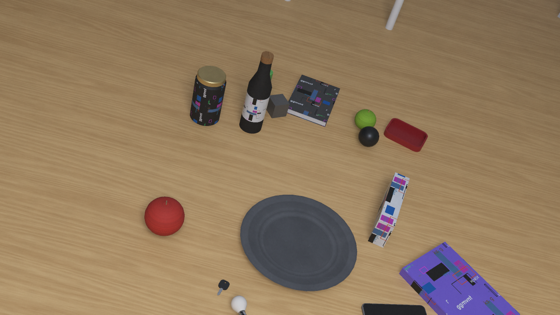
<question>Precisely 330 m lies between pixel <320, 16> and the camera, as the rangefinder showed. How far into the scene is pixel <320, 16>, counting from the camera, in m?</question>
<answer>330 m can't be right. It looks like about 2.09 m.</answer>
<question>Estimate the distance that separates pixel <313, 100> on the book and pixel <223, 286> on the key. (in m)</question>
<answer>0.69 m</answer>
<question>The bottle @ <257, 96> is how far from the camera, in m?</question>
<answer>1.48 m</answer>
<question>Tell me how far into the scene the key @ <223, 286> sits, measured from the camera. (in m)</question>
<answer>1.21 m</answer>
